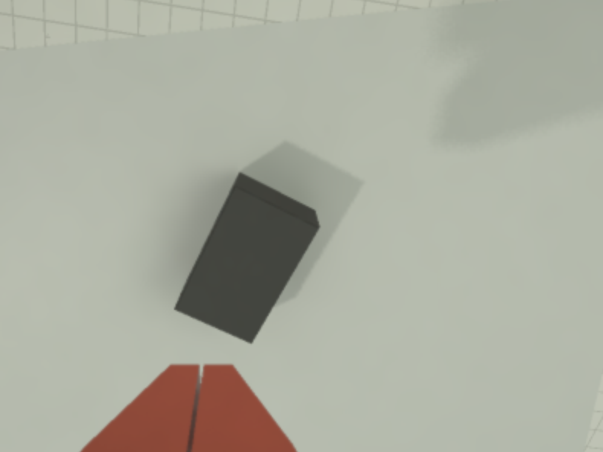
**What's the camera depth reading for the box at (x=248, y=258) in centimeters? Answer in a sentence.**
The camera is 18.4 cm from the box at (x=248, y=258).

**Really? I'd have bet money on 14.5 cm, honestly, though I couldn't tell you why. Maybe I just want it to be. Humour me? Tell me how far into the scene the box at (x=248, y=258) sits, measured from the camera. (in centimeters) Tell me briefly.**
Close to 18.4 cm.

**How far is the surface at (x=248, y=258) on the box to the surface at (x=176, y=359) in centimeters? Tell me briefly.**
Straight line: 8.1 cm.

